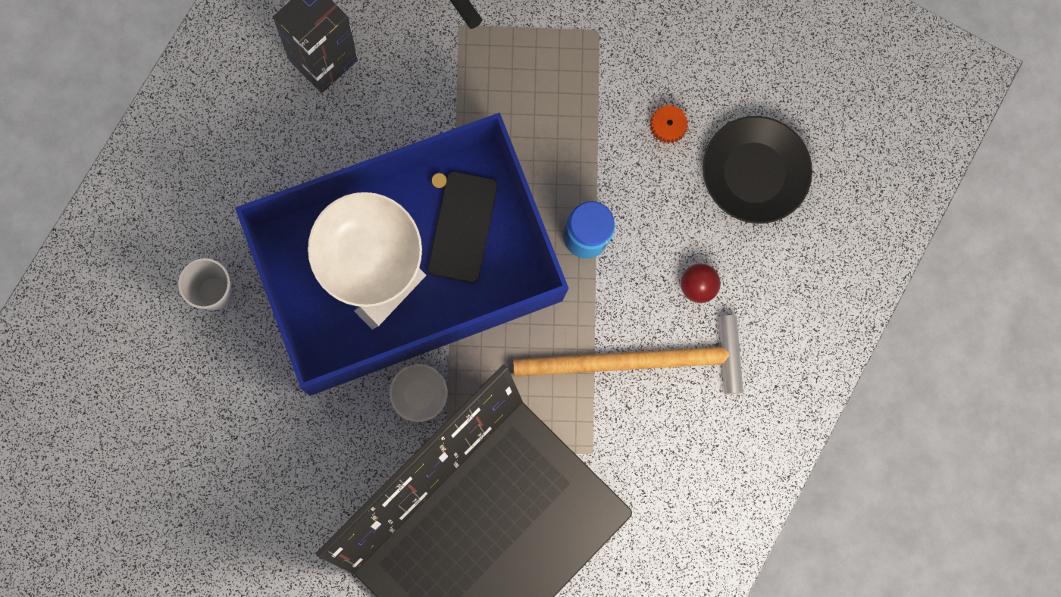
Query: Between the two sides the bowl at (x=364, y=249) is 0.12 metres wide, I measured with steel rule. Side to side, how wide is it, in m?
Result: Using the given value, 0.12 metres.
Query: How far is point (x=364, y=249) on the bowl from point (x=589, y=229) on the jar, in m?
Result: It comes to 0.24 metres.
